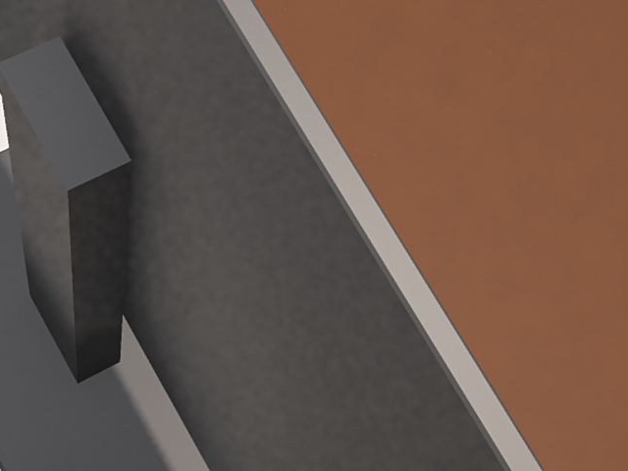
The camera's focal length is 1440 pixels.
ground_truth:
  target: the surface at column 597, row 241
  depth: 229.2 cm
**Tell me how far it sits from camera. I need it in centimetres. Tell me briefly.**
229.2 cm.

